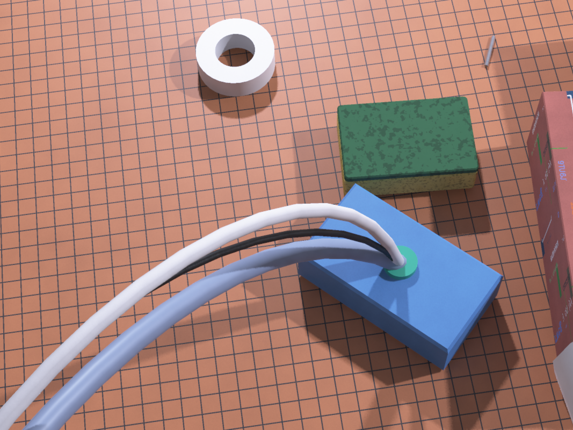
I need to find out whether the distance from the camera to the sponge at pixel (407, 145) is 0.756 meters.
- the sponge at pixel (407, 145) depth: 0.845 meters
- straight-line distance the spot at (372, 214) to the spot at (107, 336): 0.208 meters
